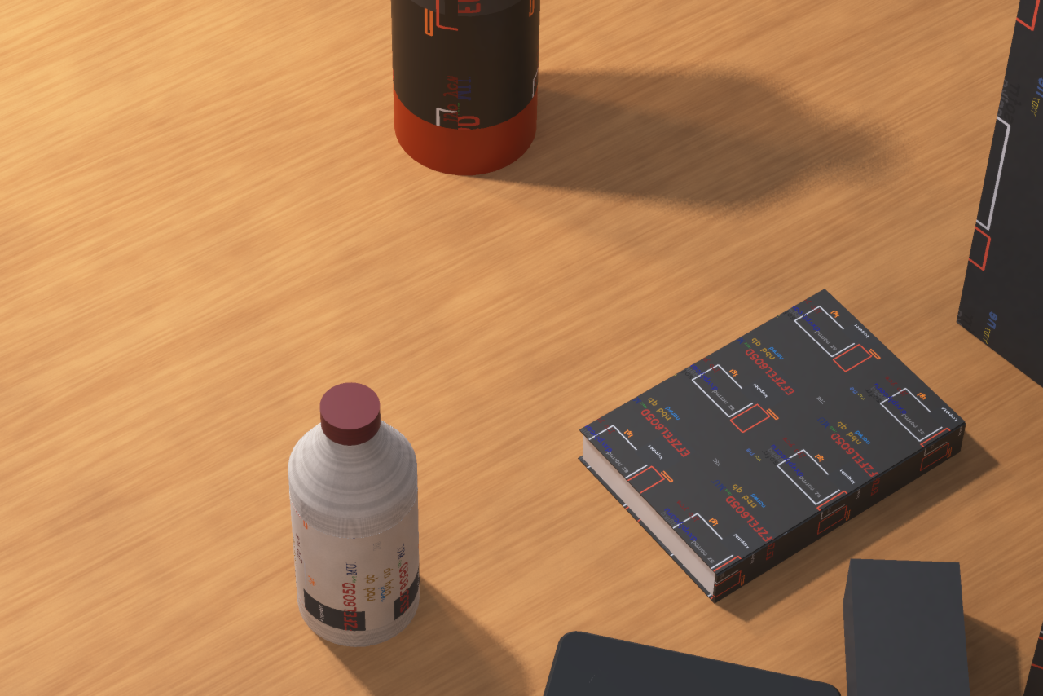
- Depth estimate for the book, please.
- About 1.63 m from the camera.
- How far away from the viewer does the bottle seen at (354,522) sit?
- It's roughly 1.49 m from the lens.
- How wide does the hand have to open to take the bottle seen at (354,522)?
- I'd say 0.06 m.
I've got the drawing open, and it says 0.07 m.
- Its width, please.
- 0.07 m, as you mentioned.
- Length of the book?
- It's 0.2 m long.
